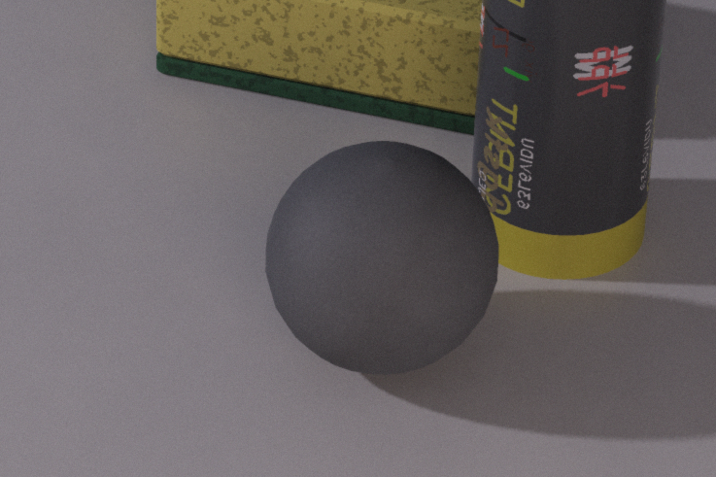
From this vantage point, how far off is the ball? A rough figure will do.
Looks like 89 centimetres.
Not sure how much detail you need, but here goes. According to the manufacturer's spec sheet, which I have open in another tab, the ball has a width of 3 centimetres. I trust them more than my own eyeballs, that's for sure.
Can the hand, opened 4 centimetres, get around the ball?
Yes
